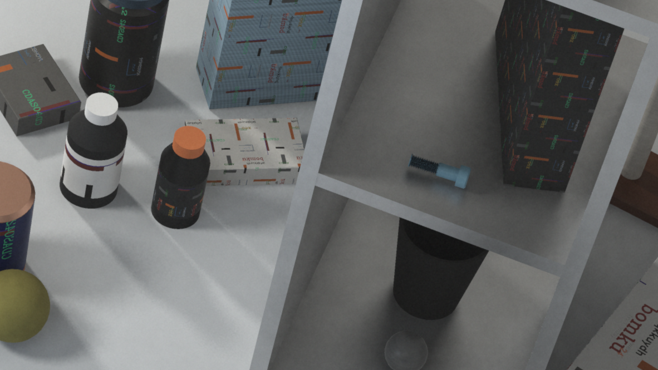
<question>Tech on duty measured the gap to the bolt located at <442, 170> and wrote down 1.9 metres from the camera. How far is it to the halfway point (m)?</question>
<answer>0.95 metres</answer>
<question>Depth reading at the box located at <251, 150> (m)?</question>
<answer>2.22 metres</answer>
